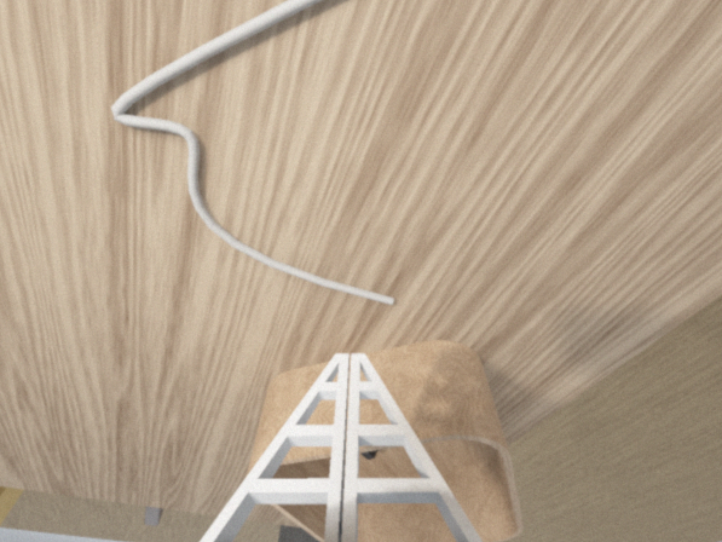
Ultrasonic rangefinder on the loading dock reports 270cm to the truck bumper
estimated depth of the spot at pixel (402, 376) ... 24.3cm
